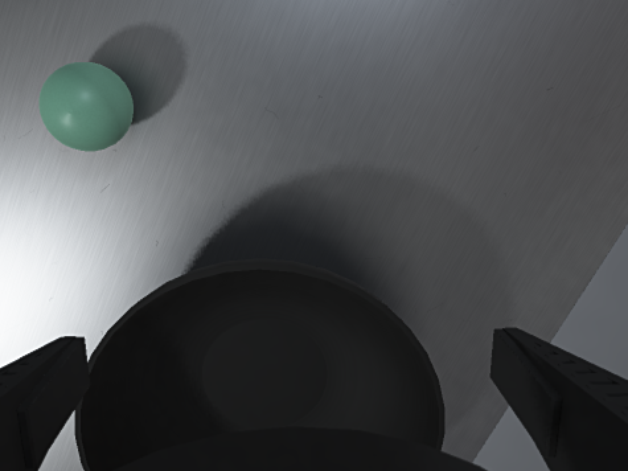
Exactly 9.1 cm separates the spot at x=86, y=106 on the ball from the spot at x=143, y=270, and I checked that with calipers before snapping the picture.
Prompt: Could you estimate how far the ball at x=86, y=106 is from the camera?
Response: ~19.7 cm

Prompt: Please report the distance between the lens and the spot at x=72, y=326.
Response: ~26.6 cm

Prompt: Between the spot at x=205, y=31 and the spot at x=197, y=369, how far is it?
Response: ~16.7 cm

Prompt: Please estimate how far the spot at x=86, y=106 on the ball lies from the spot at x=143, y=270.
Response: 9.1 cm

